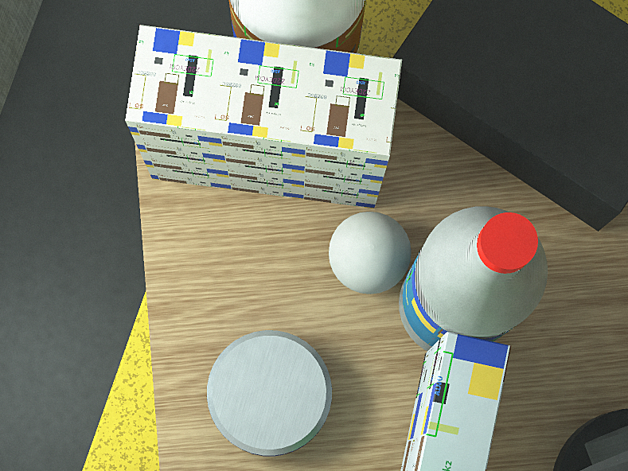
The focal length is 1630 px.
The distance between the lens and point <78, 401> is 184.4 centimeters.
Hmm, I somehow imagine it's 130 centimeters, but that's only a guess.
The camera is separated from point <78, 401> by 184.4 centimeters.
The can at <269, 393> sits 109.7 centimeters from the camera.
